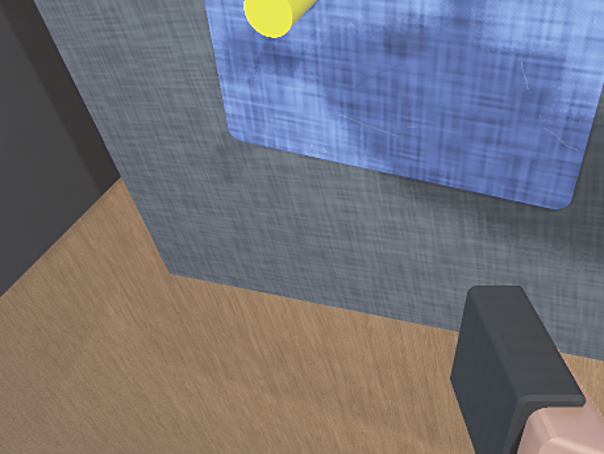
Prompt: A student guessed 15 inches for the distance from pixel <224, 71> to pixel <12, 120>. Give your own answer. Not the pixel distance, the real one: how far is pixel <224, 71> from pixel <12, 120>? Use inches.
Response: 16.3

